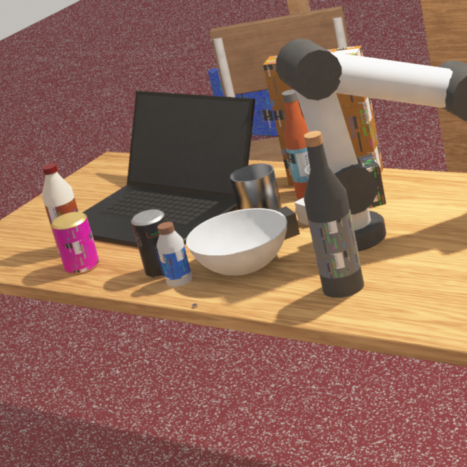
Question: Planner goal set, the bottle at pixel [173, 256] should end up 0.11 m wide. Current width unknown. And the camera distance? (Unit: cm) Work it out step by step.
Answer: Actual size ≈ 4.9 cm
Edge pixels: (160, 257), (185, 250)
Size in the image = √((185 - 160)² + (257 - 250)²) = 26 px
Focal length ≈ 1300 px
Depth = focal length × actual size / size in the image = 1300 × 4.9 / 26 = 245.0 cm
